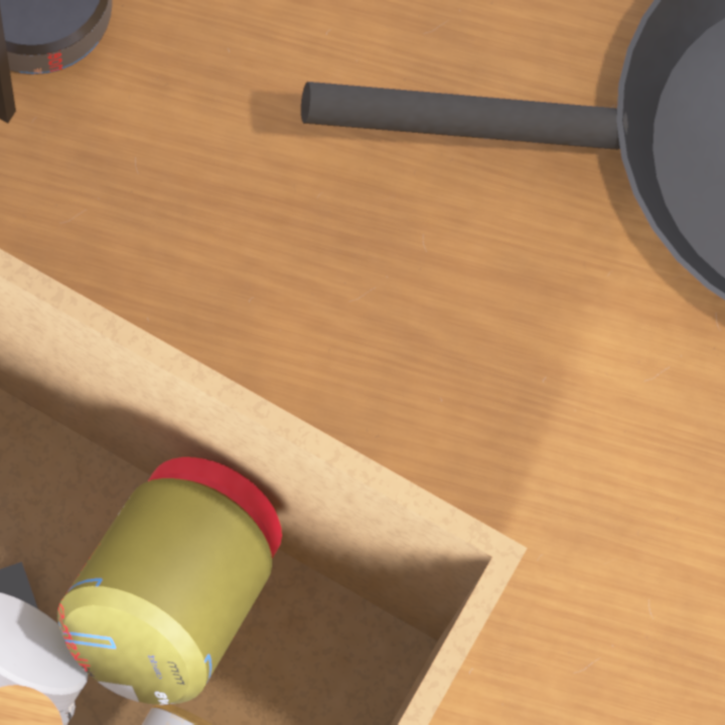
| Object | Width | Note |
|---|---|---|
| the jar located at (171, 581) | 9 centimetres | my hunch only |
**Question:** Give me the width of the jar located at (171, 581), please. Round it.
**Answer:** I'd put it at 7 centimetres.

